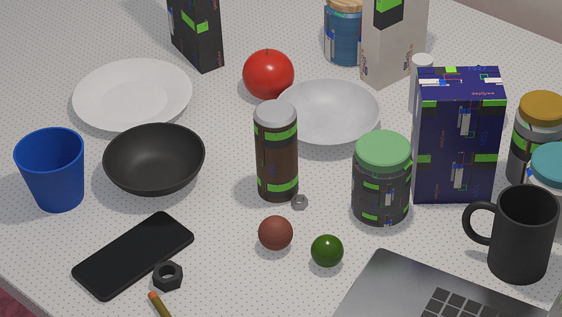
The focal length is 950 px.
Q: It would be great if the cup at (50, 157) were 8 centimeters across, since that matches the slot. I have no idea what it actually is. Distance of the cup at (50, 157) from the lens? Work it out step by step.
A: True size ≈ 8.0 cm
Endpoints: (27, 184), (83, 153)
Size in pixels = √((83 − 27)² + (184 − 153)²) = 64 px
Distance = focal length × true size ÷ size in pixels = 950 × 8.0 ÷ 64 = 118.8 cm
